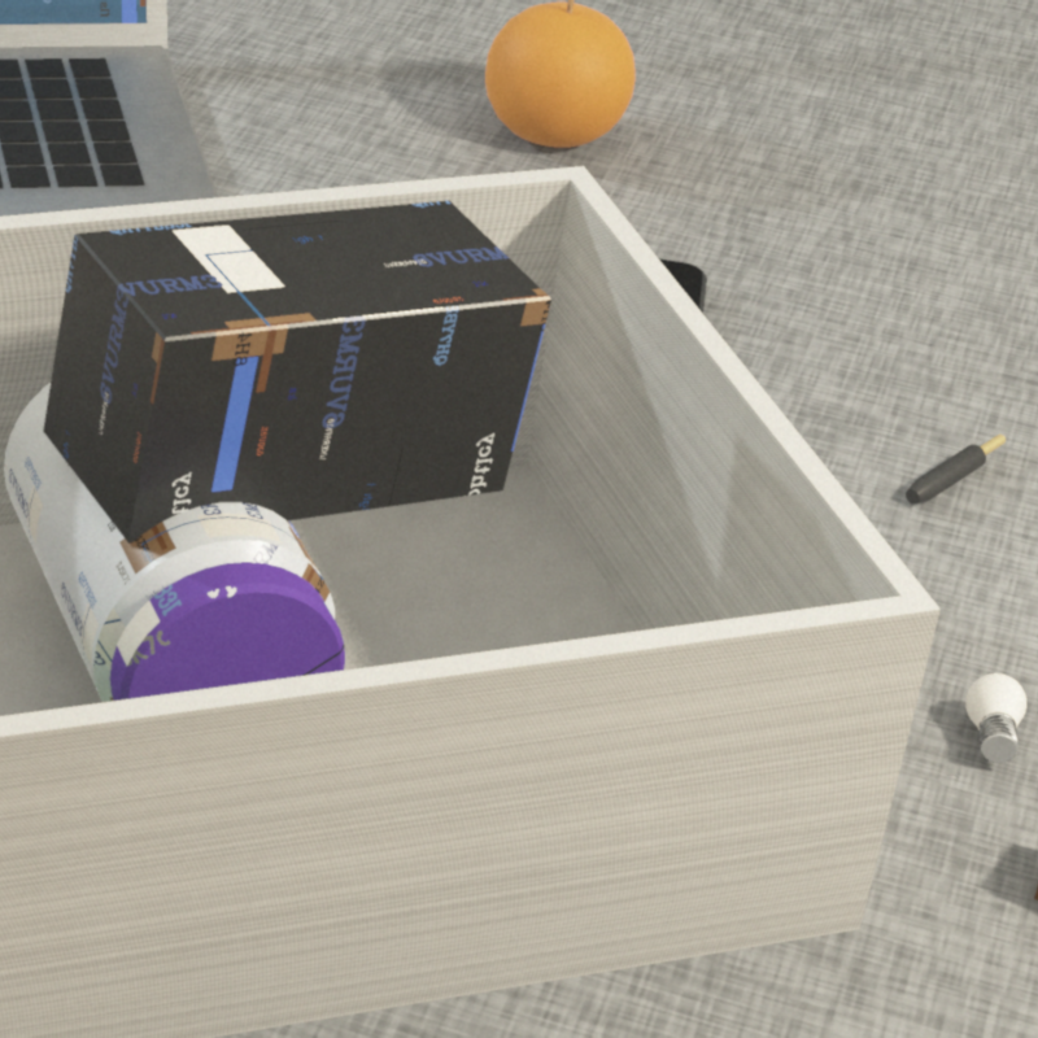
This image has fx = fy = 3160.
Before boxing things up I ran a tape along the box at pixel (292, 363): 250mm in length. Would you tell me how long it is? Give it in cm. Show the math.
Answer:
True span ≈ 25.0 cm (given)
So the length is 25.0 cm.
